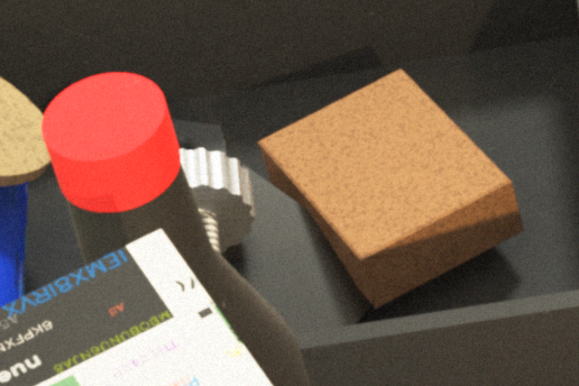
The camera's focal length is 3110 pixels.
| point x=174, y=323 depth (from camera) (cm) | 68 |
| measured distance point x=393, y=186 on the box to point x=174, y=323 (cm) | 30.6 |
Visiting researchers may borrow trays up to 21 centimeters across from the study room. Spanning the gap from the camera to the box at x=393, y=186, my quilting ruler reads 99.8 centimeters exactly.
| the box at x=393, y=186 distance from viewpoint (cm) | 99.8 |
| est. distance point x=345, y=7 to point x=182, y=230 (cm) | 32.1 |
